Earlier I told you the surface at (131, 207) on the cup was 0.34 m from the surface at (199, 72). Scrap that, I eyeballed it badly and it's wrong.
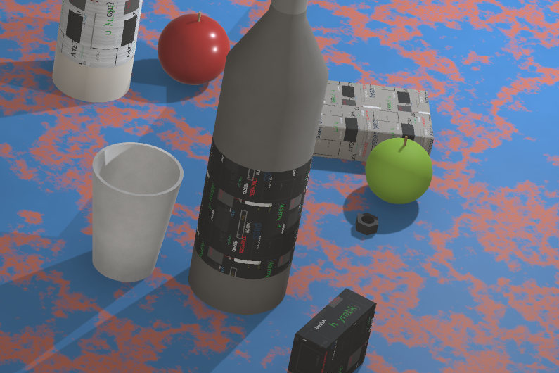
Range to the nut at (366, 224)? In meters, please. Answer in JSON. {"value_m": 2.61}
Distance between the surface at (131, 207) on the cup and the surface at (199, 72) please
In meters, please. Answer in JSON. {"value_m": 0.33}
